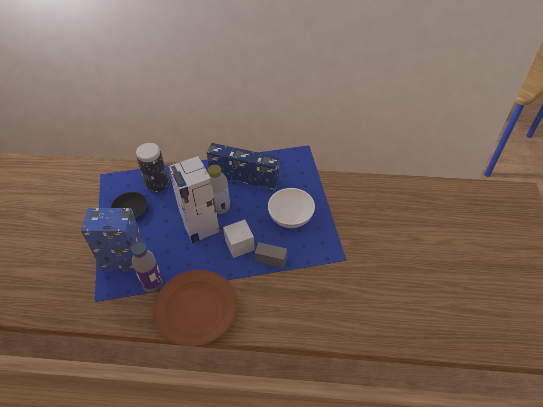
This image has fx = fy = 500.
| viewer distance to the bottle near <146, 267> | 1.05 m. |
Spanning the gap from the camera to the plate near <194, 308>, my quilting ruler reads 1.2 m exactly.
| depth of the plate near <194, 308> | 1.2 m. |
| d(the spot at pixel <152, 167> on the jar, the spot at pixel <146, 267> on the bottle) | 0.32 m. |
